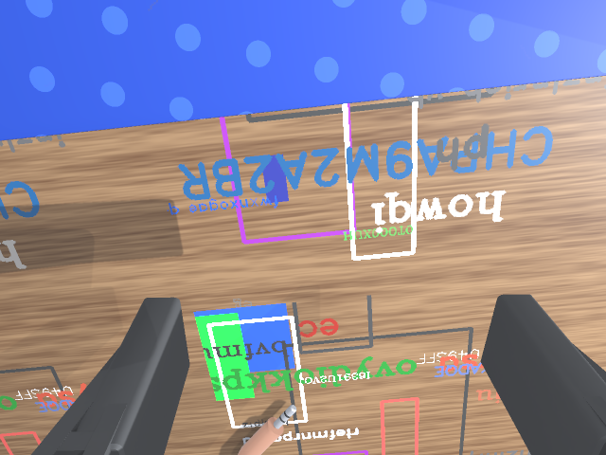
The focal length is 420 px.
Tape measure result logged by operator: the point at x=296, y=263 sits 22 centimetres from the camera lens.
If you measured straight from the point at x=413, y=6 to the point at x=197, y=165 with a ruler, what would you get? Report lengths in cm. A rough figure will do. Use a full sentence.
The distance from the point at x=413, y=6 to the point at x=197, y=165 is 11 centimetres.
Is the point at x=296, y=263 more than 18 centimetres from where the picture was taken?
Yep
